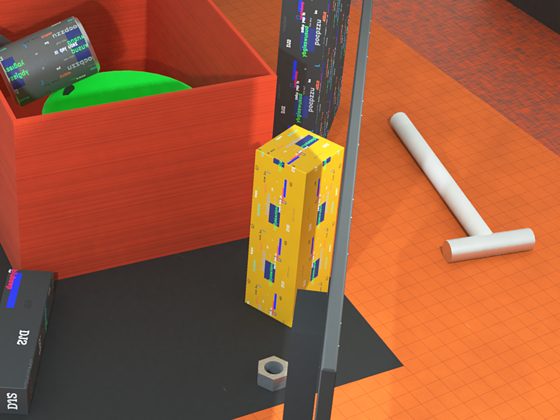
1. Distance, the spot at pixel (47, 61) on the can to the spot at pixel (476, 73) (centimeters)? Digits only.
243.7
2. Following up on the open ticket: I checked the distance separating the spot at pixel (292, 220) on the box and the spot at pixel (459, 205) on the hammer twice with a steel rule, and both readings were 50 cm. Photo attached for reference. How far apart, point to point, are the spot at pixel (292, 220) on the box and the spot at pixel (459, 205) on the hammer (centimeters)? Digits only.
50
